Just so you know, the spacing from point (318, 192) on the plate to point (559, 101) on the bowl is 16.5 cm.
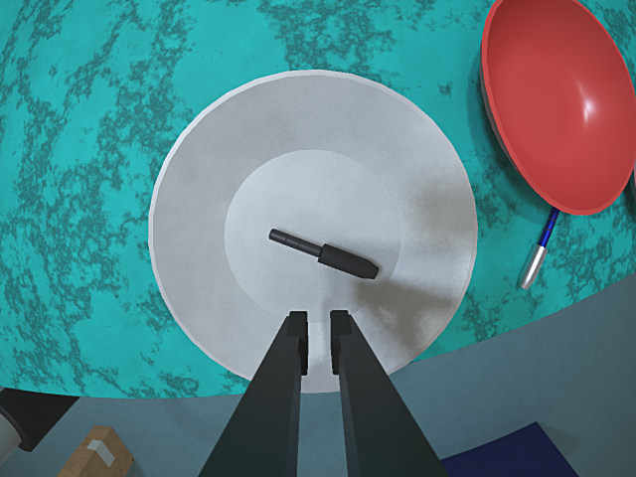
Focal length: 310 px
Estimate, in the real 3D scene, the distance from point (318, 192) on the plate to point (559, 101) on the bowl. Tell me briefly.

The stated value is 16.5 cm.

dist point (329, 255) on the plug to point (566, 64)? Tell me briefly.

I get 19.5 cm.

